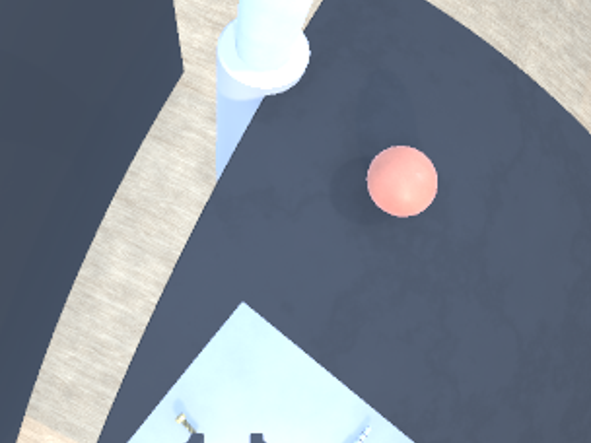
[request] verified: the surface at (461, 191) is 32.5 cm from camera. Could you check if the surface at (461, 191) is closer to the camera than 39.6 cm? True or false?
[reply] true
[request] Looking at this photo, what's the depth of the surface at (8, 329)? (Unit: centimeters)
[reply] It's 46 cm away.
